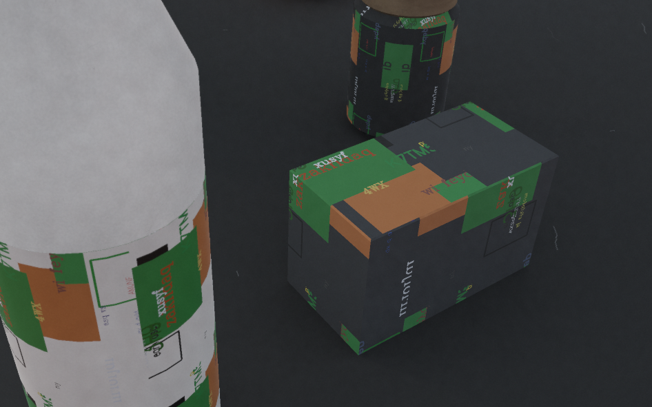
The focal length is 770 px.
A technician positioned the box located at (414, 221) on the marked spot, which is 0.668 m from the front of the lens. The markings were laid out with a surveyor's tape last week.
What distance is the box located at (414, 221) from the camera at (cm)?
66.8 cm
